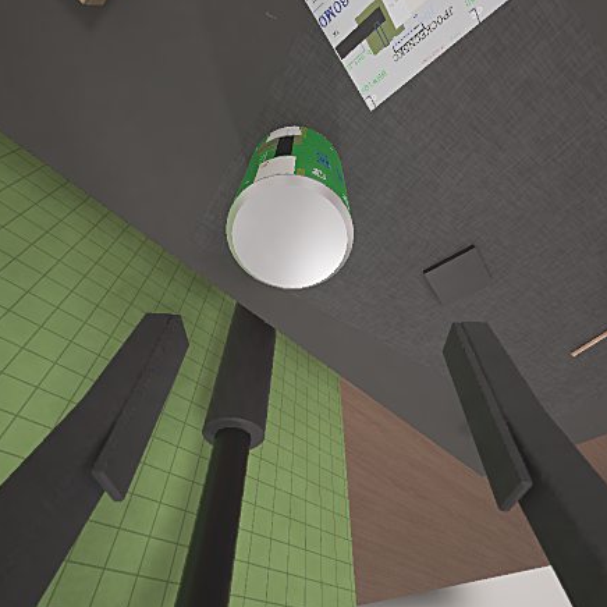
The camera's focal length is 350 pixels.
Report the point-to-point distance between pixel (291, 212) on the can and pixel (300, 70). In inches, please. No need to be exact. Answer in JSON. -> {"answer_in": 5}
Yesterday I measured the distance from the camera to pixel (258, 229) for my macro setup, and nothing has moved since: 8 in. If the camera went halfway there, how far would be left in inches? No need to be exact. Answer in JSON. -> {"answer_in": 4}
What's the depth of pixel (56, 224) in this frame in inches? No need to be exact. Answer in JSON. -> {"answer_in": 27}
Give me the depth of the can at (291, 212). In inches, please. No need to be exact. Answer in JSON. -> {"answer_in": 8}
